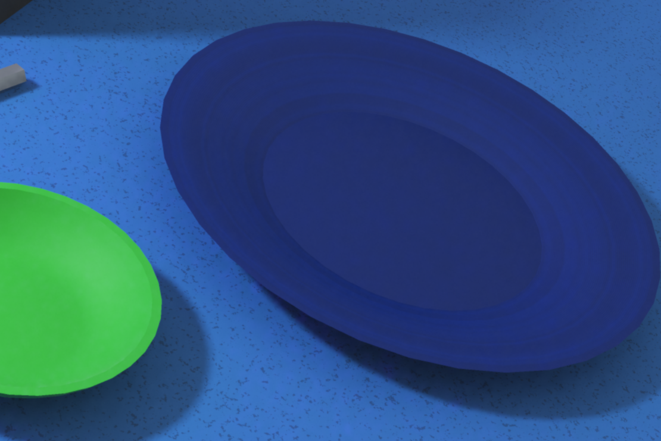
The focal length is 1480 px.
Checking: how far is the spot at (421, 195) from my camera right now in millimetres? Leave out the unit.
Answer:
570
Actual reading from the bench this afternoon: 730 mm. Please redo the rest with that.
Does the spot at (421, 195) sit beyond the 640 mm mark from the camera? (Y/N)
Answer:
Y.
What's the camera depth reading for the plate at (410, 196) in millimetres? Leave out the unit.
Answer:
726
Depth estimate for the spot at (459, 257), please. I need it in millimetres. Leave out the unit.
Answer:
702
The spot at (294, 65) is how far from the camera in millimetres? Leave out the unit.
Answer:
762
